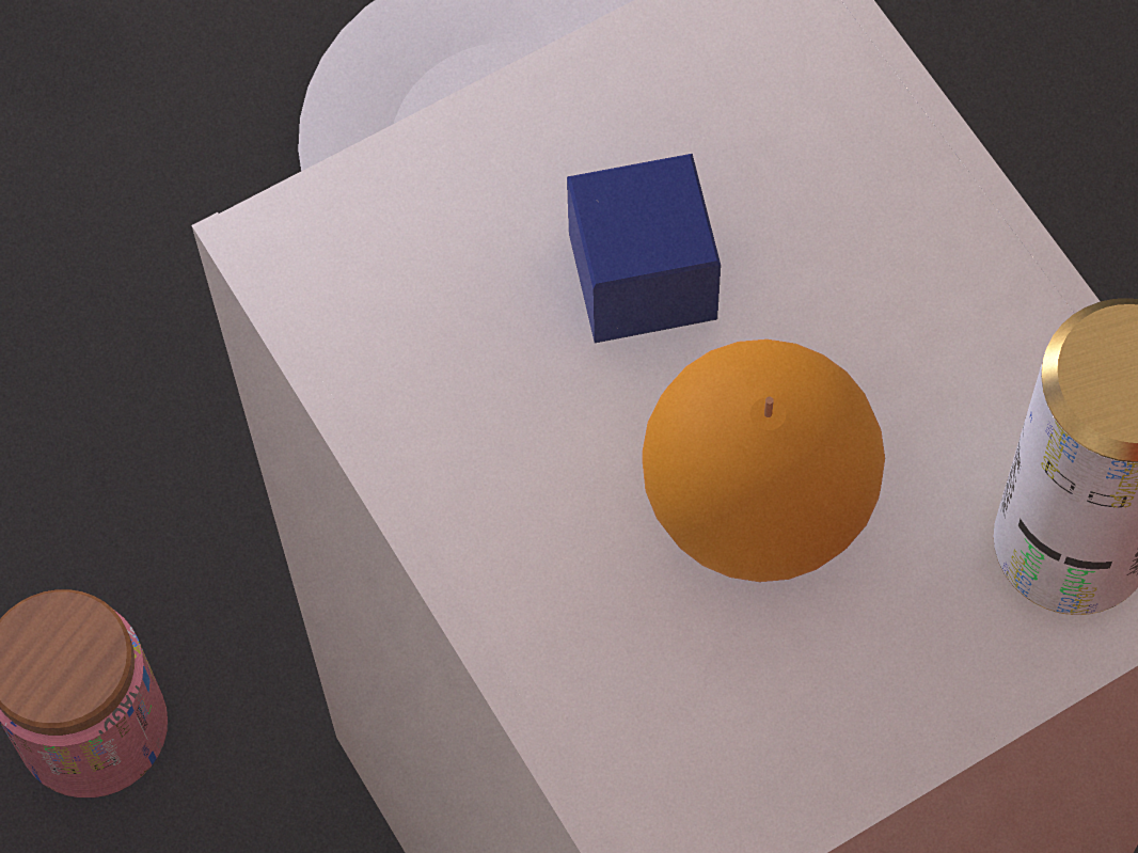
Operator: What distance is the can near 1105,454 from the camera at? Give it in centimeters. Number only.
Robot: 85.8
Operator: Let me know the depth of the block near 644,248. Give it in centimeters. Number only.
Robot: 98.1
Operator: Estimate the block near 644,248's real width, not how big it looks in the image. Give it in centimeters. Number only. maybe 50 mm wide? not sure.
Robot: 4.6
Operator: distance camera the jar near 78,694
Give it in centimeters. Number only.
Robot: 143.5
